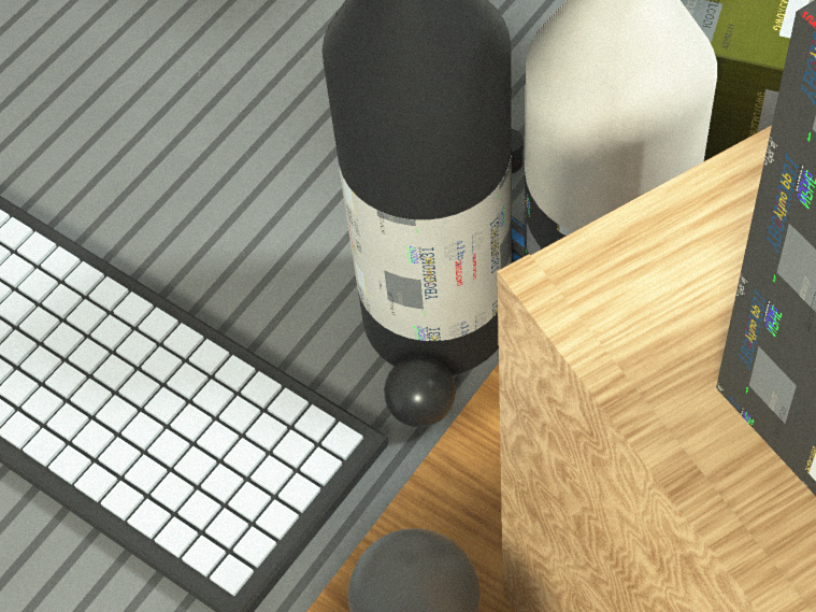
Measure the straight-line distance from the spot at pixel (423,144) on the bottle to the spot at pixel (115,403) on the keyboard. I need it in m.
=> 0.269 m
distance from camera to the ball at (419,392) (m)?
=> 0.871 m
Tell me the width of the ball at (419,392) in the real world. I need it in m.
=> 0.039 m
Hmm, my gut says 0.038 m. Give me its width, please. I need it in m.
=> 0.039 m
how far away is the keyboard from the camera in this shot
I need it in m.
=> 0.892 m
